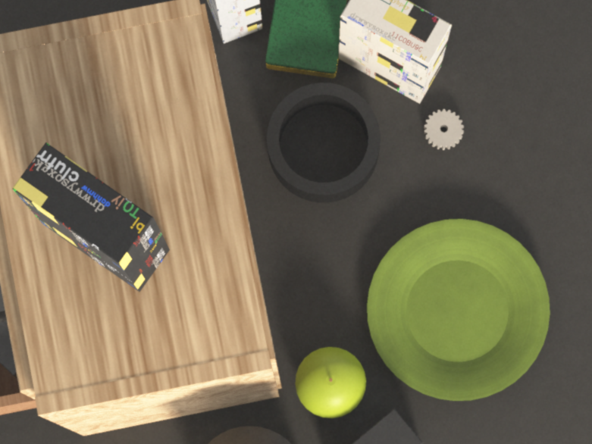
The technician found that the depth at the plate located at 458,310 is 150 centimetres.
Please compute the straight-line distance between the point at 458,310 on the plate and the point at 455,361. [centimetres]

3

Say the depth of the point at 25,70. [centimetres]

127

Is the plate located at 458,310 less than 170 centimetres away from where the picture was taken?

yes

